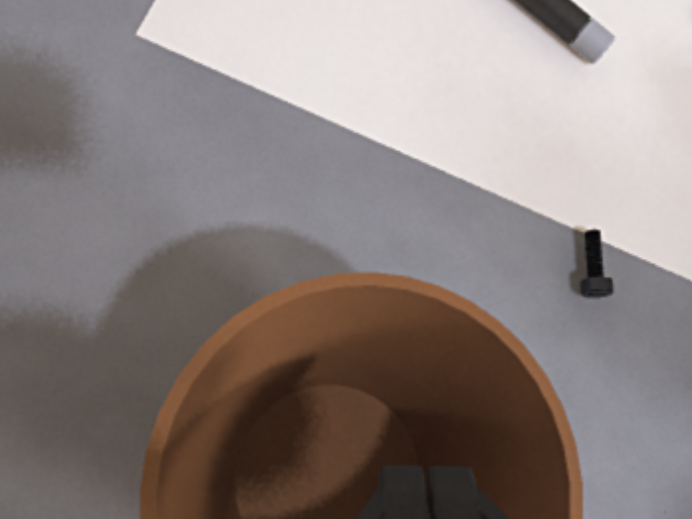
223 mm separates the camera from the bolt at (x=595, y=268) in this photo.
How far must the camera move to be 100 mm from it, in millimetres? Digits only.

123

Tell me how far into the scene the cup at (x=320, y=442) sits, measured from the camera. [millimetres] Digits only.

193

